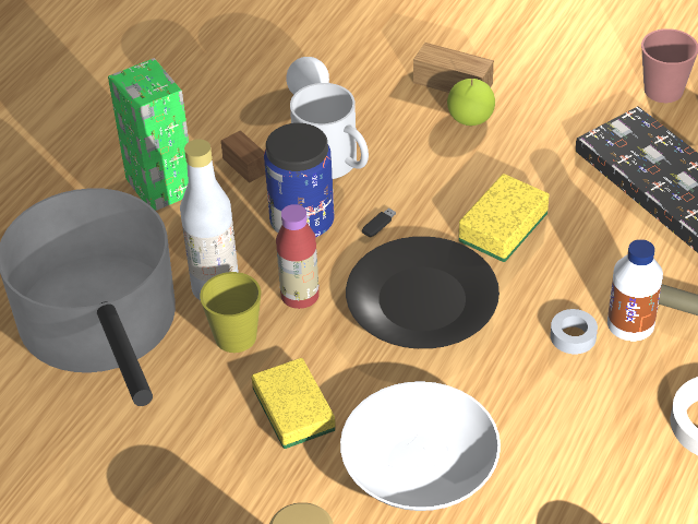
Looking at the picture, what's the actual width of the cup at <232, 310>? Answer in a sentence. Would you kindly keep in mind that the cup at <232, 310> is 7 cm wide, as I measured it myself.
Measured across, the cup at <232, 310> comes to 7 cm.
